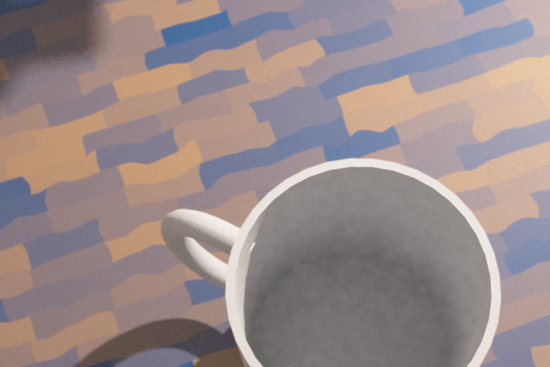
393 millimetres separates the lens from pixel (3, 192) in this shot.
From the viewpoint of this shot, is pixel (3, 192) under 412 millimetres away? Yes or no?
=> Yes.
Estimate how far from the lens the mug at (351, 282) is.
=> Roughly 372 millimetres.
